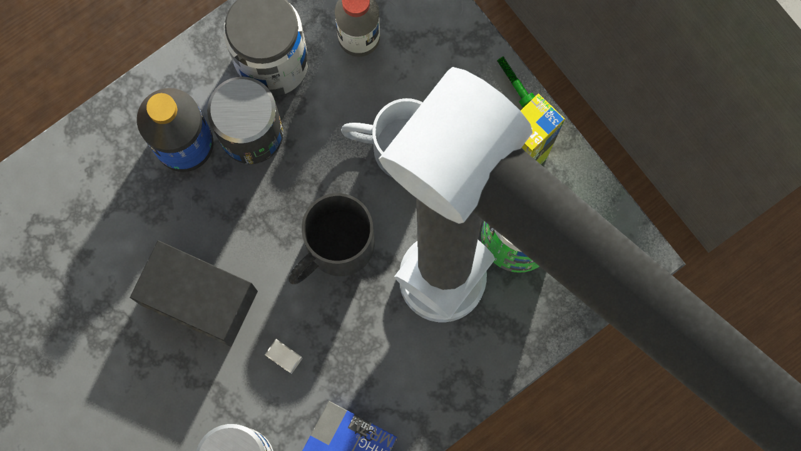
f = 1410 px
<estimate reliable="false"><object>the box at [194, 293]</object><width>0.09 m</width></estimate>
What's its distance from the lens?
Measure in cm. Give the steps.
Physical size ≈ 7.1 cm
Endpoints: (180, 323), (208, 263)
Apparent size = √((208 - 180)² + (323 - 263)²) = 66 px
Distance = focal length × physical size / apparent size = 1410 × 7.1 / 66 = 151.7 cm
